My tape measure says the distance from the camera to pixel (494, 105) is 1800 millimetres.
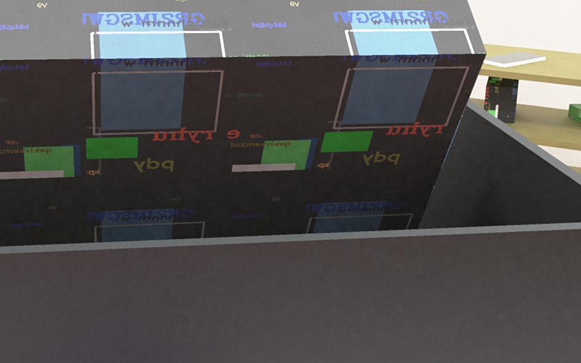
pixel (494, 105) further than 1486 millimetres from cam Yes
